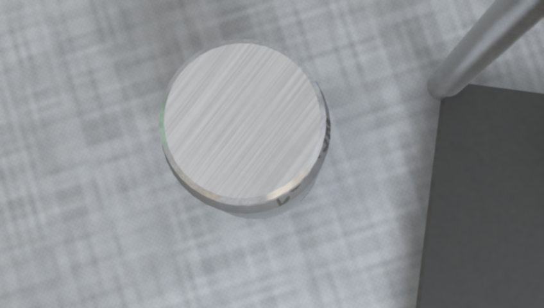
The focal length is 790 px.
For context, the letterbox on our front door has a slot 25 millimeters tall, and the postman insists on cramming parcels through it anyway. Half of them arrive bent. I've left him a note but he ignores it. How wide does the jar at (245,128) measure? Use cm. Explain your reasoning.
Distance from the camera ~ 26.9 cm
Opposite edges: (164, 94), (324, 158)
Size in the image = sqrt((324 - 164)**2 + (158 - 94)**2) = 172 px
Actual size = distance from the camera * size in the image / focal length = 26.9 * 172 / 790 = 5.9 cm
